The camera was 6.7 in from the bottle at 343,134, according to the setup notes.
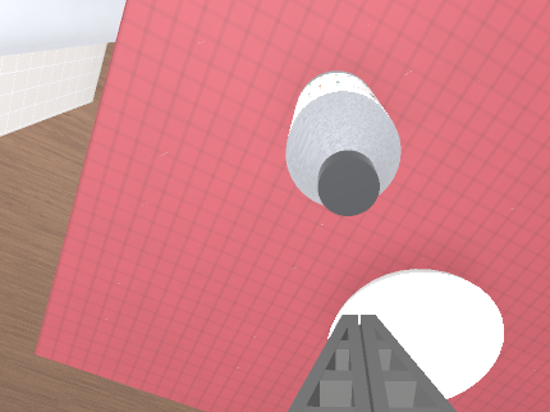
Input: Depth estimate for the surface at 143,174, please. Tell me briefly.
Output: 12.3 in from the camera.
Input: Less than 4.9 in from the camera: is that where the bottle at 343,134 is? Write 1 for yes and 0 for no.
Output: 0
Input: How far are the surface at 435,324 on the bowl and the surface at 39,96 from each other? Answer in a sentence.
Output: It comes to 28.8 in.
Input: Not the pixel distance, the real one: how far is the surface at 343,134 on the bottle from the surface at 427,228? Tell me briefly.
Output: Straight line: 6.7 in.
